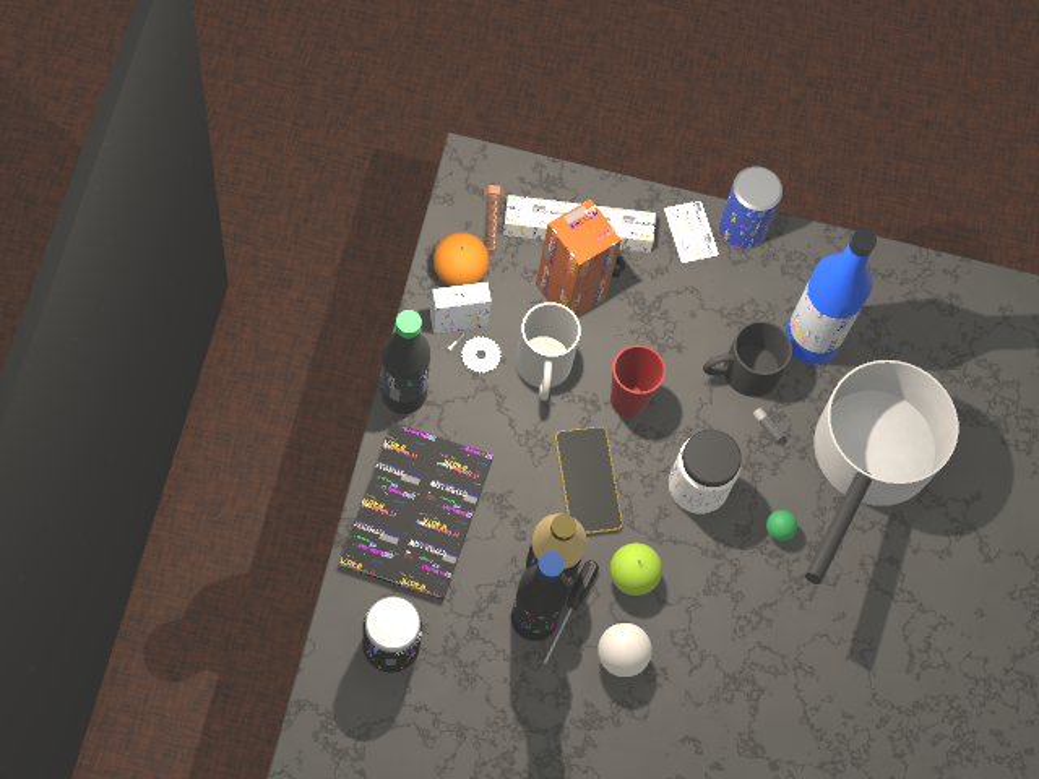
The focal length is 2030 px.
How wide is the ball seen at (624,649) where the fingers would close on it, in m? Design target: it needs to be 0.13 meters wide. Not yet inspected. 0.06
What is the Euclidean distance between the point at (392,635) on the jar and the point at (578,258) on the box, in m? 0.53
